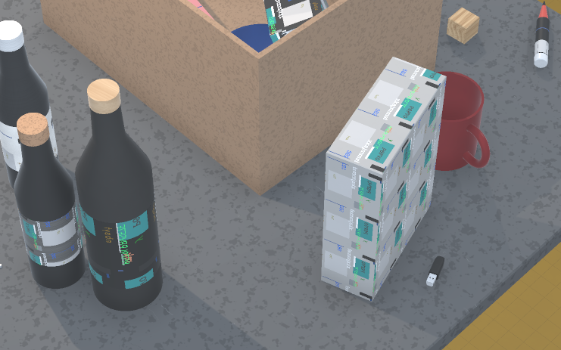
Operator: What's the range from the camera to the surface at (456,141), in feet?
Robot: 5.5 ft
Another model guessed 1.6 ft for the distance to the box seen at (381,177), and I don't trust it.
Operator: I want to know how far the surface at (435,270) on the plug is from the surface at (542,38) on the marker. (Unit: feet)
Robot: 1.3 ft
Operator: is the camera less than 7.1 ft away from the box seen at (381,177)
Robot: Yep
